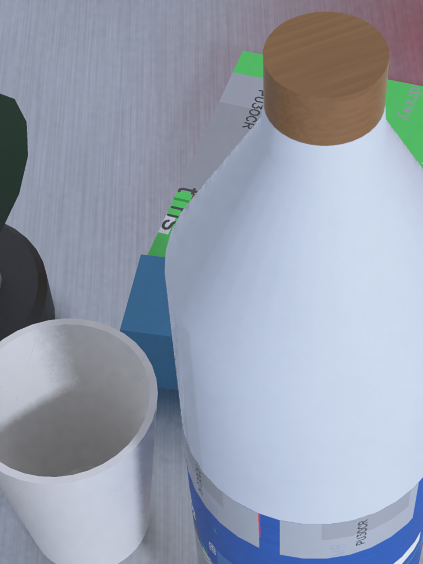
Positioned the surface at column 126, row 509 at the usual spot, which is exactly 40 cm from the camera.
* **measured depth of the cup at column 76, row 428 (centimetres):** 43.5
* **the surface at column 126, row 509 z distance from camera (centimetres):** 40
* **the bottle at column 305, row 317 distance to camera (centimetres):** 25.3
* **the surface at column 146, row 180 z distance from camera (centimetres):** 53.7
